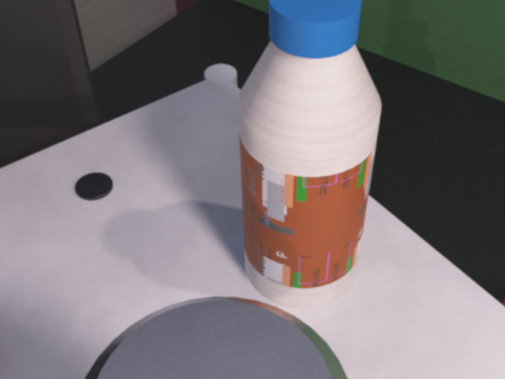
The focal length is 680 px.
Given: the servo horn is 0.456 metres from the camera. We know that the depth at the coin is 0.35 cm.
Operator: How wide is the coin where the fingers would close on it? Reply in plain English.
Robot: That'd be about 0.02 metres.
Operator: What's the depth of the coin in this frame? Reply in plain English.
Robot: Roughly 0.35 metres. The 0.35 cm figure must have the wrong number or unit.
